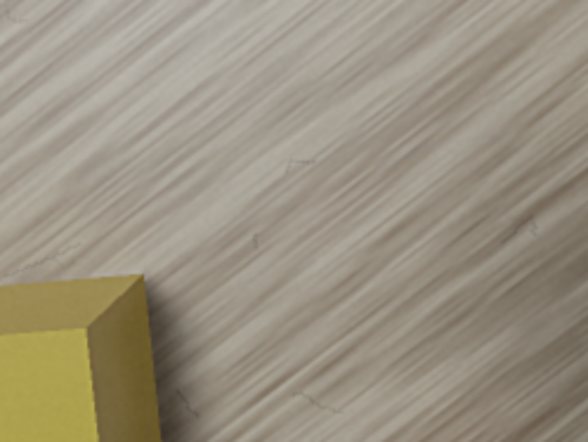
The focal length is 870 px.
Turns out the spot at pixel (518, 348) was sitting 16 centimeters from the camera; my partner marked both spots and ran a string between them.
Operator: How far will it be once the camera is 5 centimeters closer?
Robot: 11 centimeters
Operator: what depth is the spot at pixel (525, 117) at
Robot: 15.4 centimeters
